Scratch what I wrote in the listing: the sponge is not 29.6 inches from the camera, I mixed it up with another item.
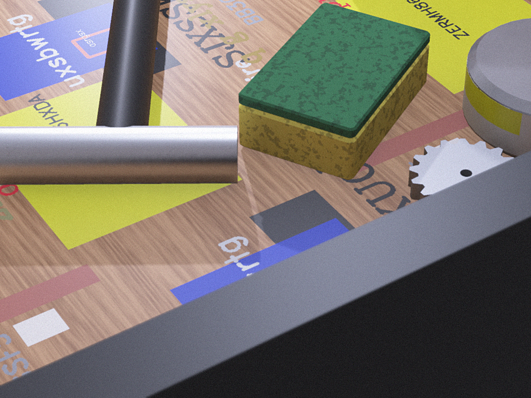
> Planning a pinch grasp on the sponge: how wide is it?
About 2.6 inches.
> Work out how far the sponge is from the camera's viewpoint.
About 26.3 inches.
